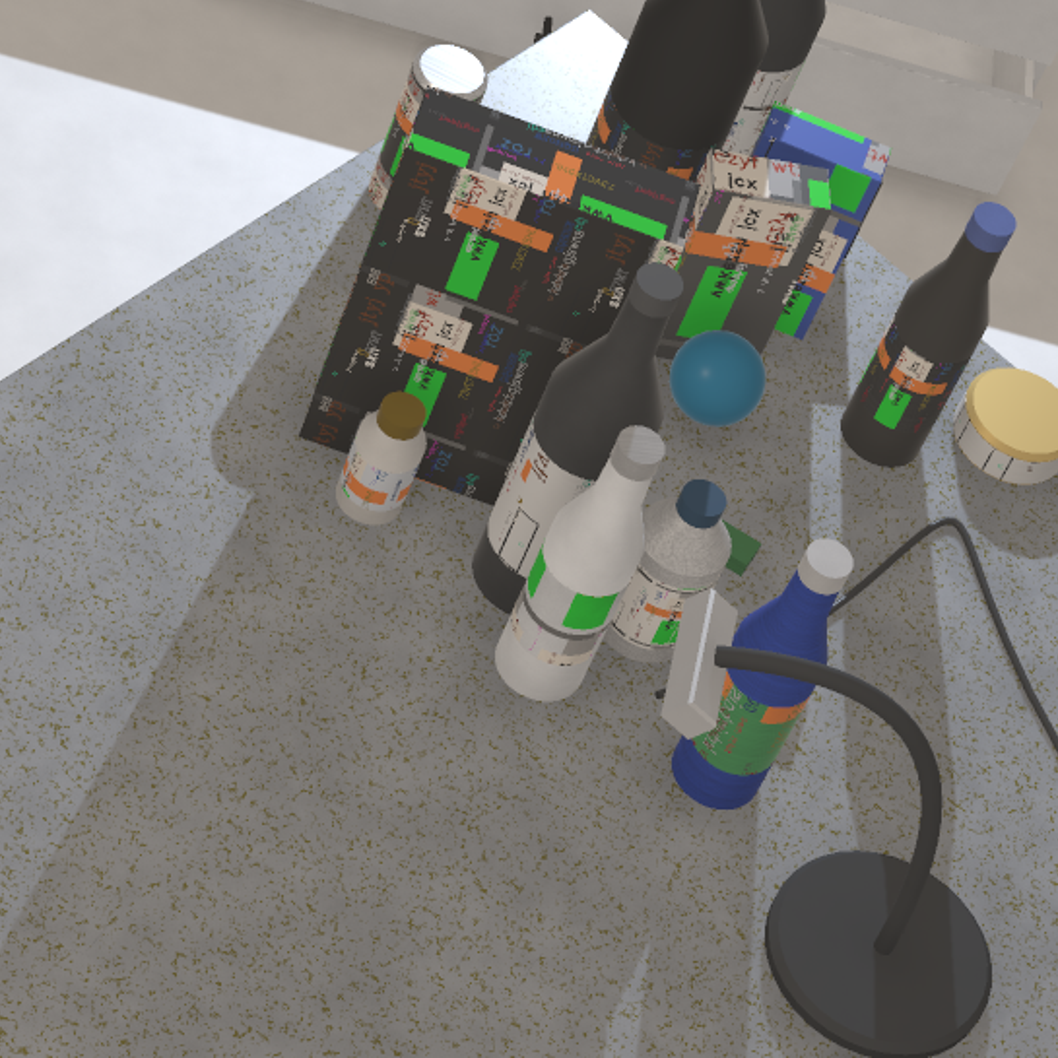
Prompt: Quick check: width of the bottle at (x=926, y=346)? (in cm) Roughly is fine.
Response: 6

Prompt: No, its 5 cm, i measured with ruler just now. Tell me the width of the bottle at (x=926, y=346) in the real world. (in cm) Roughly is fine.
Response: 5

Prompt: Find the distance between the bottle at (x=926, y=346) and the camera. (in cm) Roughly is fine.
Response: 244

